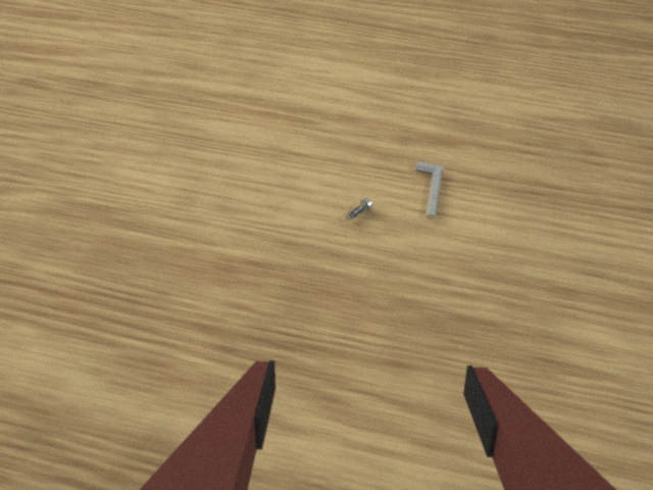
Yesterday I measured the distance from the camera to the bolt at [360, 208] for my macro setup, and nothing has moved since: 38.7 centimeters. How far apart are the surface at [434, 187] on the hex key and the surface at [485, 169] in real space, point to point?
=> Approximately 6.4 centimeters
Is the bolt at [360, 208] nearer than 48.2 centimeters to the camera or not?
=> Yes
